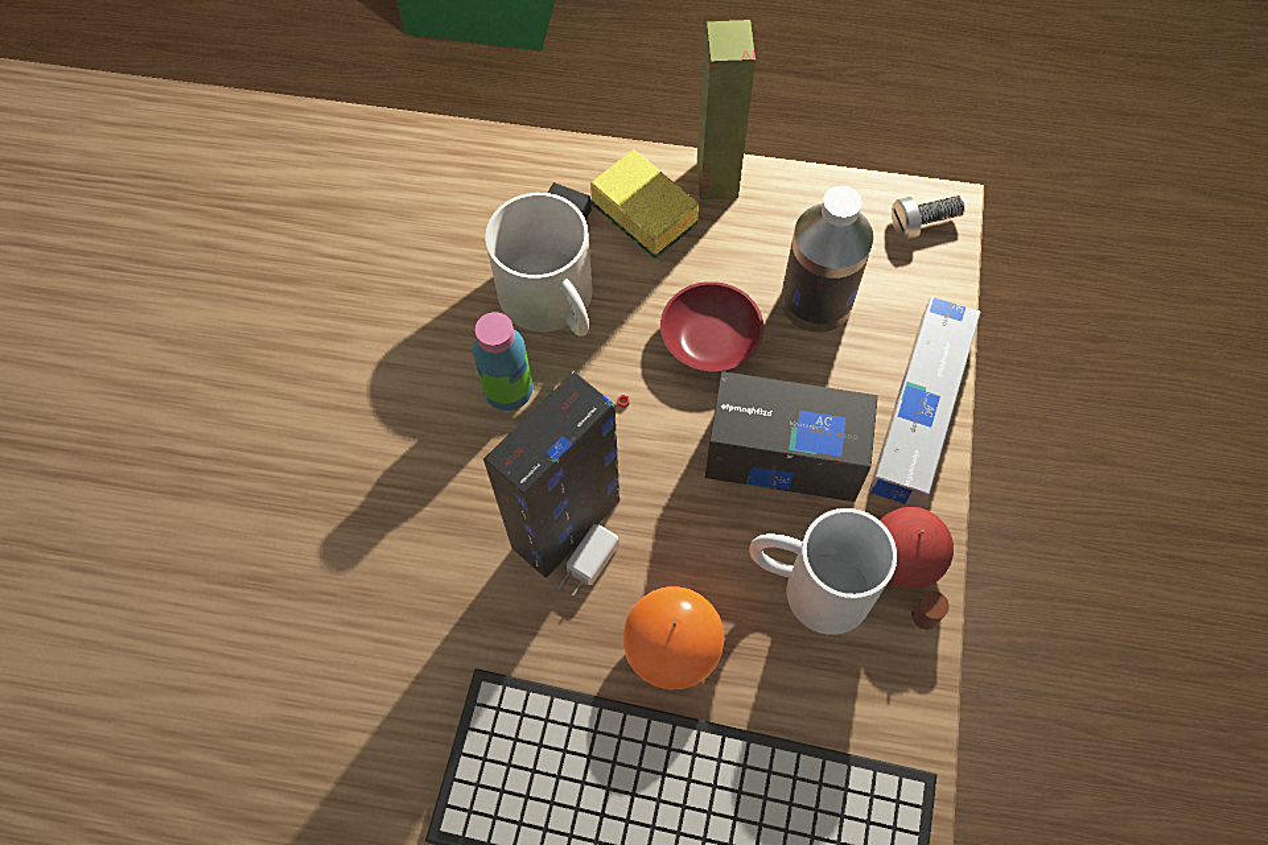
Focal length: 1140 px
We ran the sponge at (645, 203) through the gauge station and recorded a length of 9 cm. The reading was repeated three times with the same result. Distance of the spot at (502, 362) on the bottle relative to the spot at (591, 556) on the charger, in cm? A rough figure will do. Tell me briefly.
Straight line: 16 cm.
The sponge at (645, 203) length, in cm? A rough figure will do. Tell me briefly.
9 cm.
